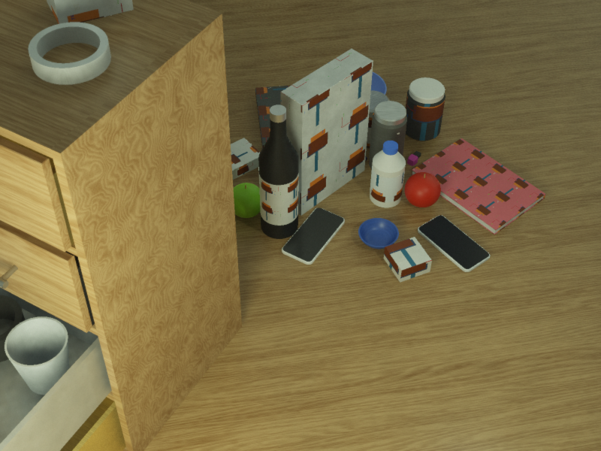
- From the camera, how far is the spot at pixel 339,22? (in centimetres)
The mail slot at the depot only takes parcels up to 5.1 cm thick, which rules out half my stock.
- 235.8 cm
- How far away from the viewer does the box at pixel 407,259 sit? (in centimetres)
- 174.7 cm
